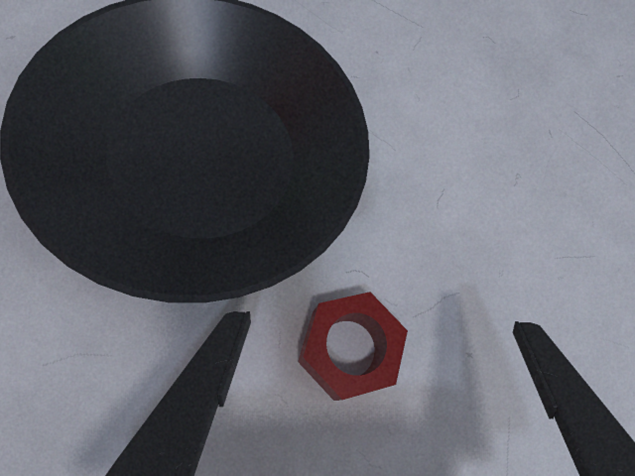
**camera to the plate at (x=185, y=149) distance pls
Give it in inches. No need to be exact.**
9

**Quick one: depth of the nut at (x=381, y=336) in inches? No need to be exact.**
8

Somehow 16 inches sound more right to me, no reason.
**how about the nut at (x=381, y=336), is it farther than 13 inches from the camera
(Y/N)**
N.

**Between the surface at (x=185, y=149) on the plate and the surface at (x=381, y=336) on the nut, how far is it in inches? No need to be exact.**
5

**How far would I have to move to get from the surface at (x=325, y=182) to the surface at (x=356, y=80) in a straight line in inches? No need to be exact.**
3

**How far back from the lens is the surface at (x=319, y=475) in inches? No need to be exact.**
8

